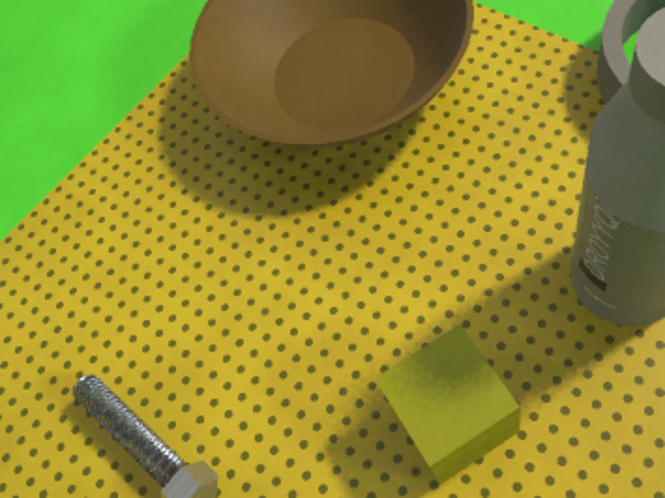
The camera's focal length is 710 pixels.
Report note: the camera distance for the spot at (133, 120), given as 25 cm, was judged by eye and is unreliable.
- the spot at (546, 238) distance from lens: 29 cm
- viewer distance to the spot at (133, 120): 37 cm
